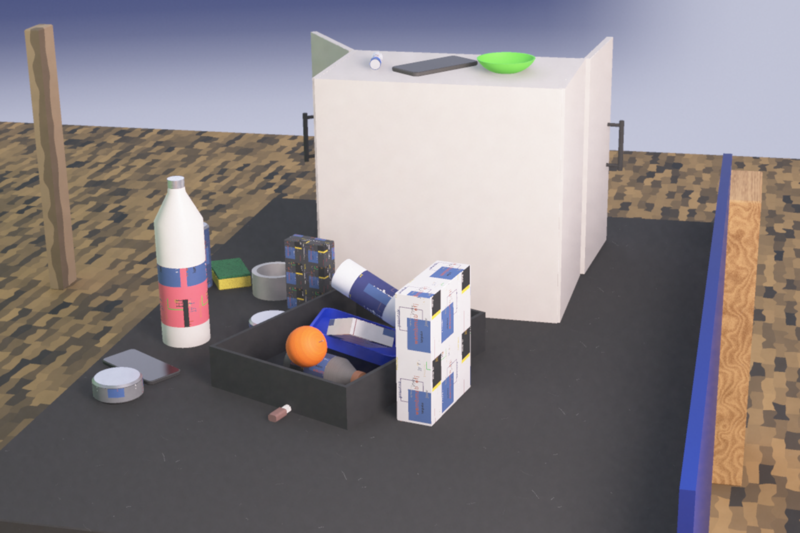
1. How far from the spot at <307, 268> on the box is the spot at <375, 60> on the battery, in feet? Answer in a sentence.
The direct distance between the spot at <375, 60> on the battery and the spot at <307, 268> on the box works out to 1.4 feet.
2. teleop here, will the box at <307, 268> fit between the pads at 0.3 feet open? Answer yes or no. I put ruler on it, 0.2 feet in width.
Yes
